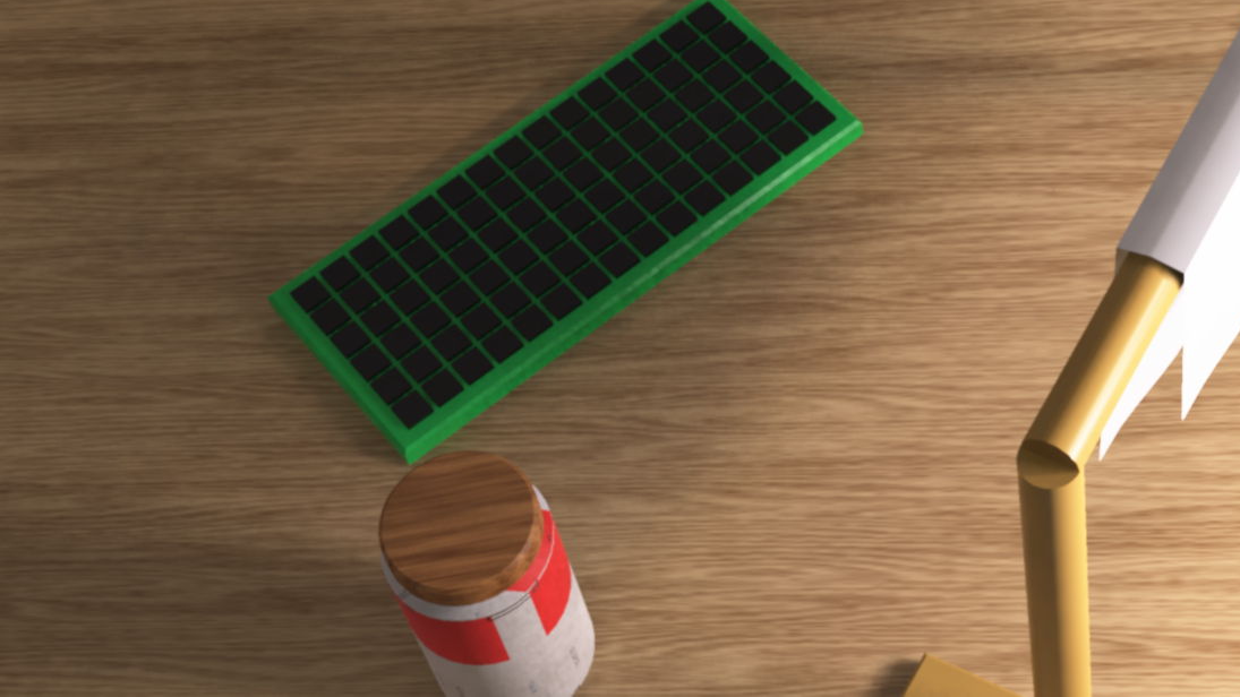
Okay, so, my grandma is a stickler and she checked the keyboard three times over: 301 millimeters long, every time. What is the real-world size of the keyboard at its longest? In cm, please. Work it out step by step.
Actual span = 30.1 cm (as stated)
No estimate is needed, so the answer is 30.1 cm.
